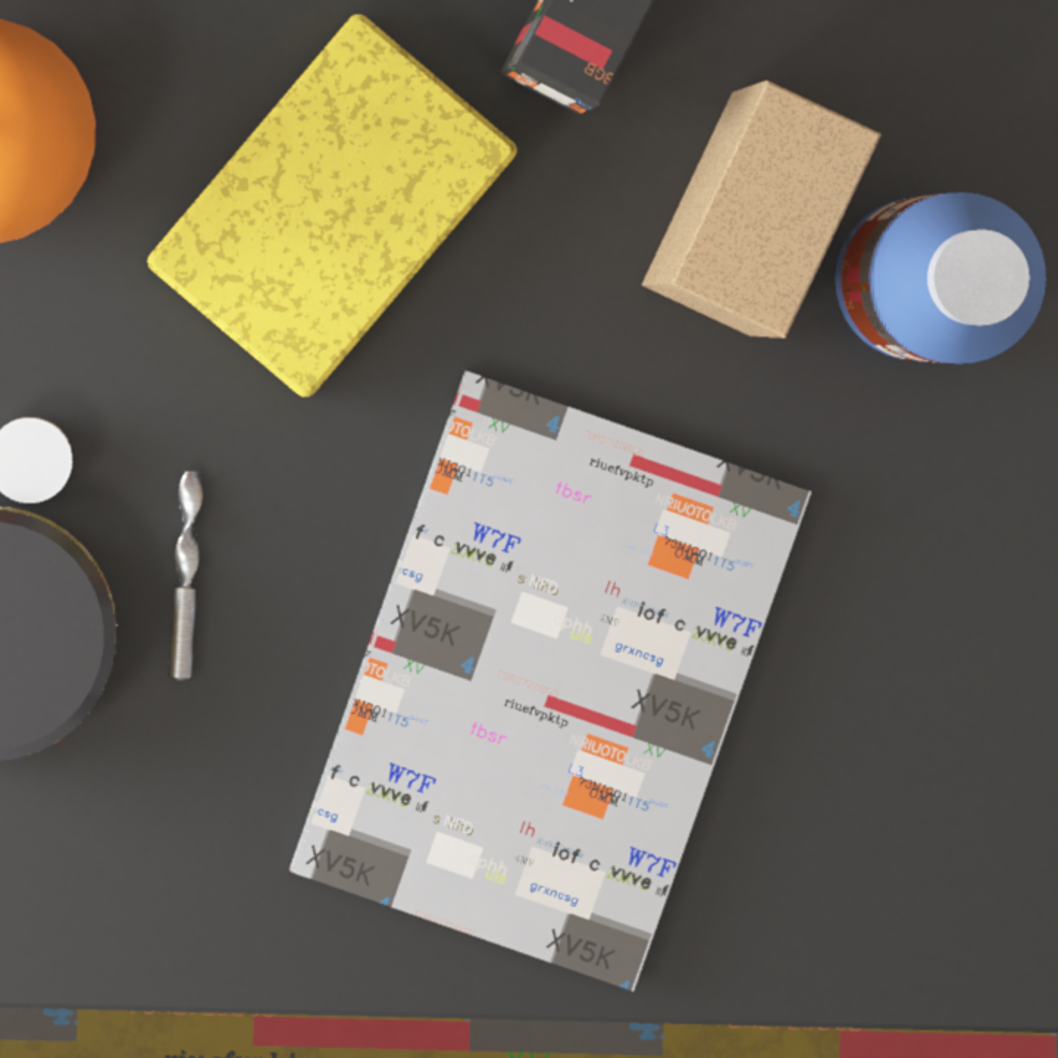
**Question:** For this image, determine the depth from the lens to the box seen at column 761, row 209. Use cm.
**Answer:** 169 centimeters

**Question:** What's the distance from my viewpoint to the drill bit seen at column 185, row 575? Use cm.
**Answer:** 179 centimeters

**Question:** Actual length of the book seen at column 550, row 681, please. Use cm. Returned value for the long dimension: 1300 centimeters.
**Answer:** It looks closer to 18 centimeters, so I'd double-check that 1300 centimeters.

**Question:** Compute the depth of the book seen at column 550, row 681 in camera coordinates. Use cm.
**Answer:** 179 centimeters

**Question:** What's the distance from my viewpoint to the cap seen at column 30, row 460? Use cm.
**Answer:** 178 centimeters

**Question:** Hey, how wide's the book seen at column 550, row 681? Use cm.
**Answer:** 12 centimeters

